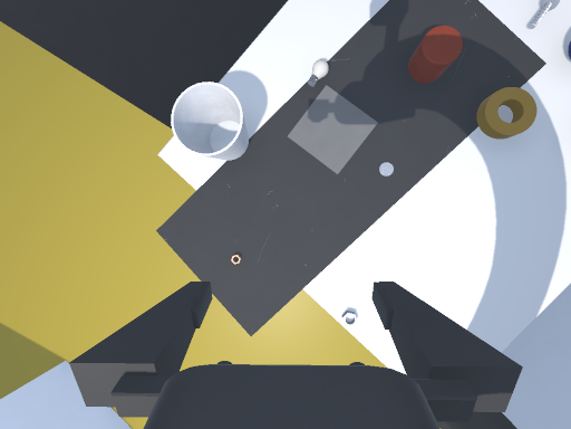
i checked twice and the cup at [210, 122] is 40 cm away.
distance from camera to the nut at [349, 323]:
39.5 cm.
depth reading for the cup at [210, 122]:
40 cm.
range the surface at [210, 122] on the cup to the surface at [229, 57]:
68.4 cm.
